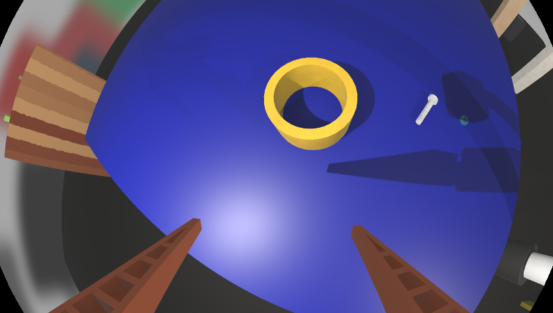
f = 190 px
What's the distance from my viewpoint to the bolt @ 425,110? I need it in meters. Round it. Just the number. 0.18
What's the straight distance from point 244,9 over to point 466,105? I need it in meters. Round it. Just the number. 0.44
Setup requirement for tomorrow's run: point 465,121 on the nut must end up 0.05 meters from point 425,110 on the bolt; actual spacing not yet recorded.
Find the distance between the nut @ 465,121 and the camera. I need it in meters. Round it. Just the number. 0.17
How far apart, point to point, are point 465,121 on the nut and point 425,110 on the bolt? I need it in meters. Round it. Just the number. 0.09
